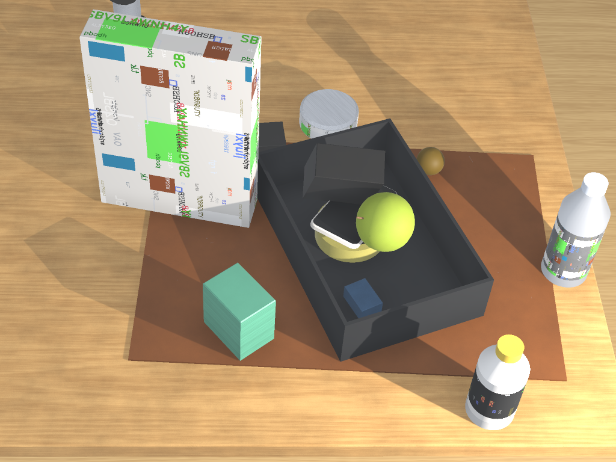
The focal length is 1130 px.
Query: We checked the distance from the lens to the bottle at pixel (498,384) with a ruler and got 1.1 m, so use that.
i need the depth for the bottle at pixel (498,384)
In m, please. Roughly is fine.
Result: 1.1 m.
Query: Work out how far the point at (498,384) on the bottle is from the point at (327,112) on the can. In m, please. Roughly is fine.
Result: 0.5 m.
